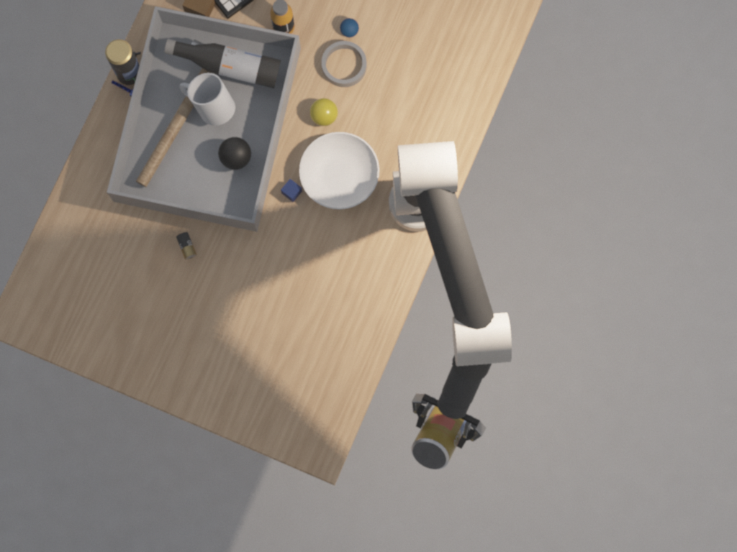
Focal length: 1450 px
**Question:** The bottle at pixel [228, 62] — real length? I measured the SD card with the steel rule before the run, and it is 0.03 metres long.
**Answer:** 0.23 metres.

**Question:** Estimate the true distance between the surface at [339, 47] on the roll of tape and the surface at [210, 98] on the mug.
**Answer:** About 0.29 metres, straight-line.

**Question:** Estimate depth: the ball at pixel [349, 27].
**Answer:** Approximately 2.98 metres.

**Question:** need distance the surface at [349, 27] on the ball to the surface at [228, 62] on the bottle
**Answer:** Around 0.26 metres.

